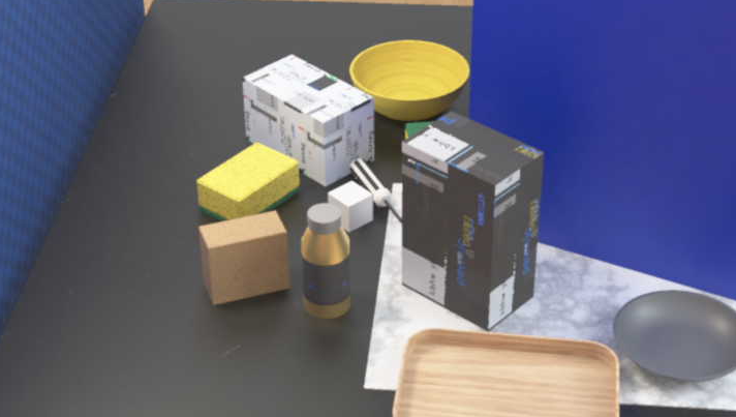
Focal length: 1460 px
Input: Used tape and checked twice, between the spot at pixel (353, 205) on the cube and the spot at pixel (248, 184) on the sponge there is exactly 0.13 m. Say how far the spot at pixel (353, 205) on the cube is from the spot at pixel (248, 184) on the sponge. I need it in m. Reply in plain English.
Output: Based on your figure, 0.13 m.
